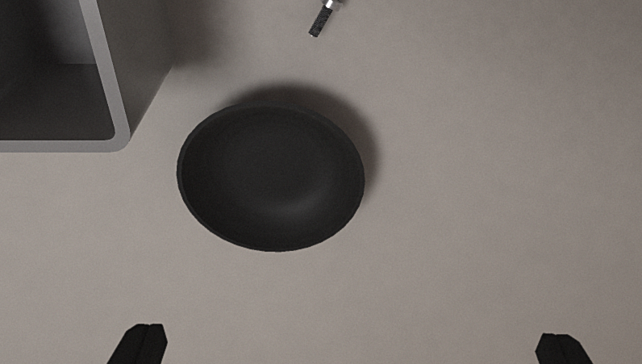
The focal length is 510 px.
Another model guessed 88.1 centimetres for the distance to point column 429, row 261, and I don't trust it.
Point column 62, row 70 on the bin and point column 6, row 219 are 14.3 centimetres apart.
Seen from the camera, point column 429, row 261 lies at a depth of 38.7 centimetres.
